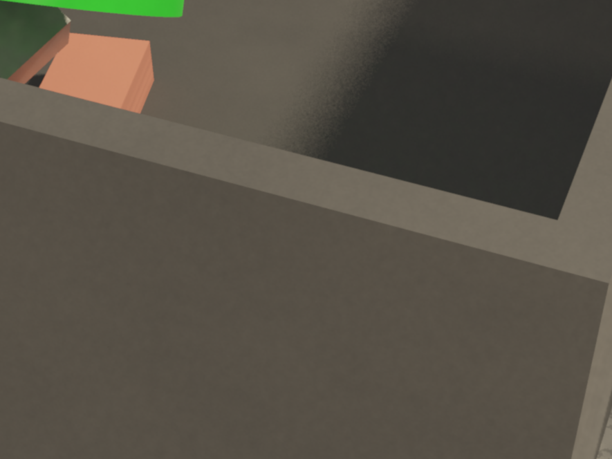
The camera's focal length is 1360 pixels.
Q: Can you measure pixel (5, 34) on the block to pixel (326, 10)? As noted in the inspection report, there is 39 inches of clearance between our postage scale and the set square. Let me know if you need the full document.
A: About 5.9 inches
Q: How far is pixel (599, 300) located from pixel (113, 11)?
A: About 7.5 inches
